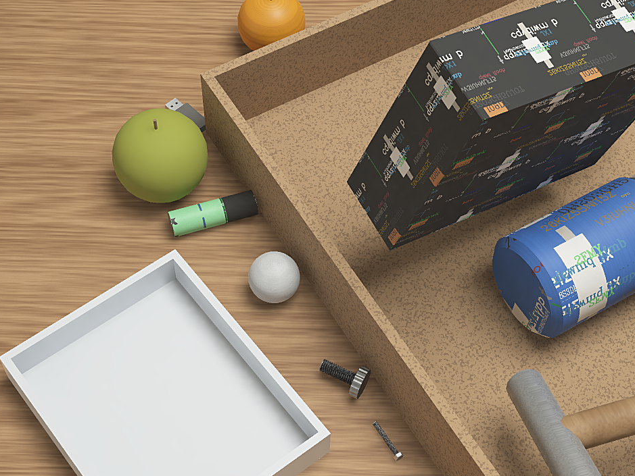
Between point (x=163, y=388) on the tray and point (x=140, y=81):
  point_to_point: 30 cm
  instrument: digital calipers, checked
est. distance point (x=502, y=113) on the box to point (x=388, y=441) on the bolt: 26.7 cm
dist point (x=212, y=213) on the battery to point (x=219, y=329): 9.8 cm
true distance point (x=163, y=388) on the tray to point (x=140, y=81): 30 cm
